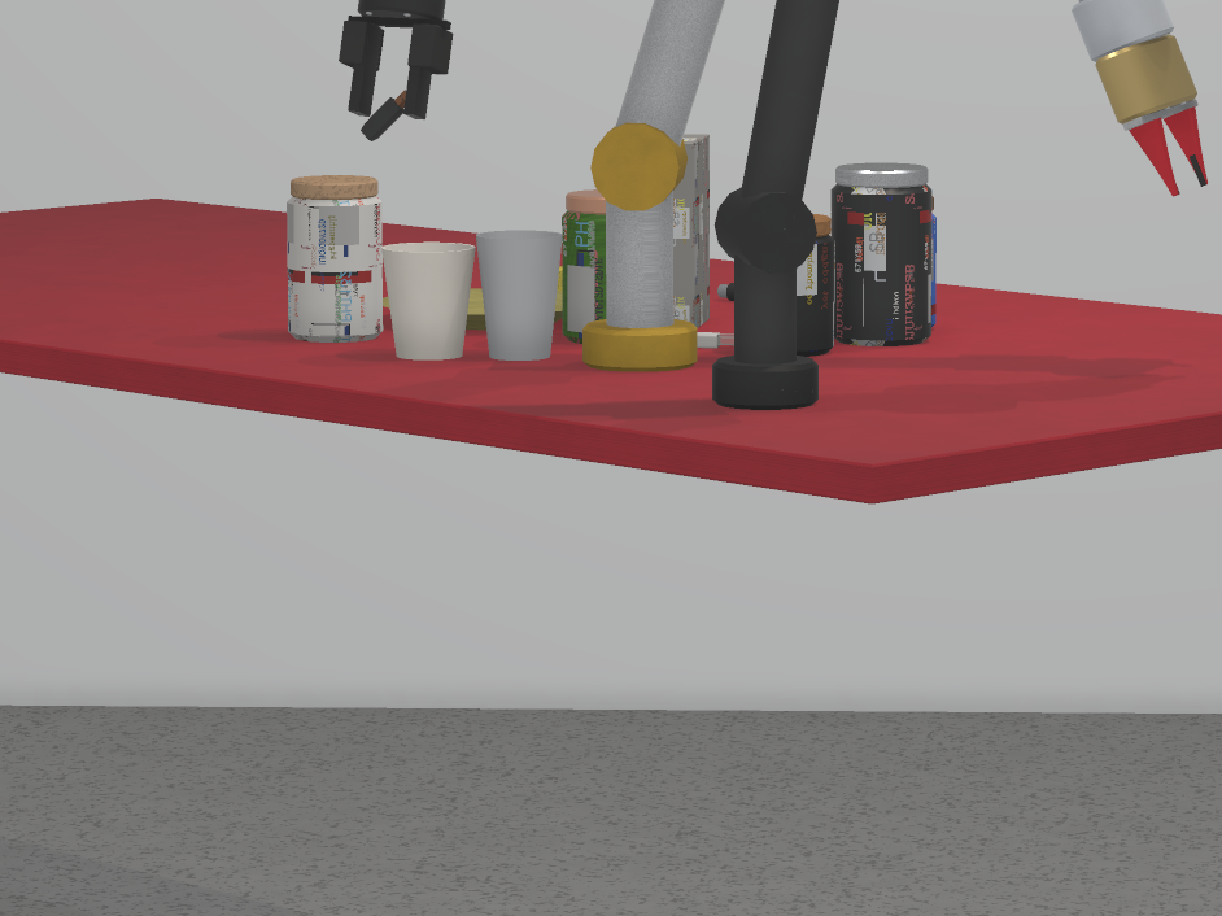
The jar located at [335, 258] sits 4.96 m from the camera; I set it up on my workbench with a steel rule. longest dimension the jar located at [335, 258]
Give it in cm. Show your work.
Depth ≈ 496.0 cm (from the question)
Edges: (334, 175), (334, 341)
Span in pixels = 341 − 175 = 166 px
Focal length ≈ 5450 px
Real span = depth × span in pixels ÷ focal length = 496.0 × 166 ÷ 5450 = 15.1 cm
